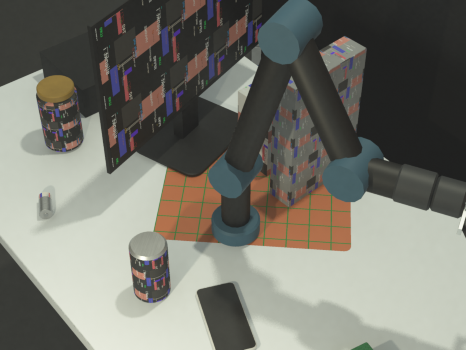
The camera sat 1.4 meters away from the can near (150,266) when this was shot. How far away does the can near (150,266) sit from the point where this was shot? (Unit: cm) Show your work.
Depth ≈ 140.0 cm (given)
So the depth is 140.0 cm.
